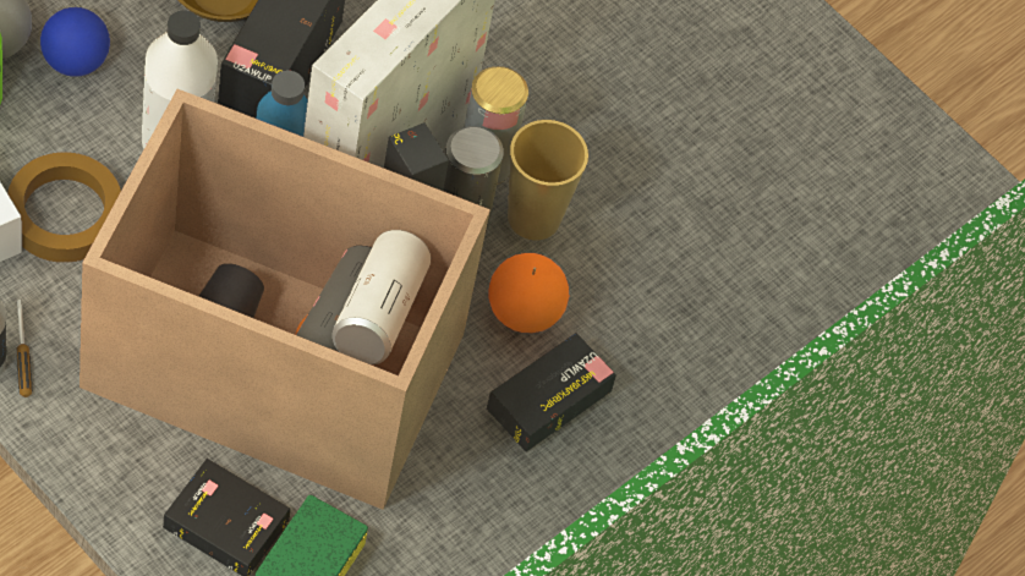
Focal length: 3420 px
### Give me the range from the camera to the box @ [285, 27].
Approximately 3.24 meters

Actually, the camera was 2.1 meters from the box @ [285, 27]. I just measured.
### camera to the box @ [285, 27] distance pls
2.1 meters

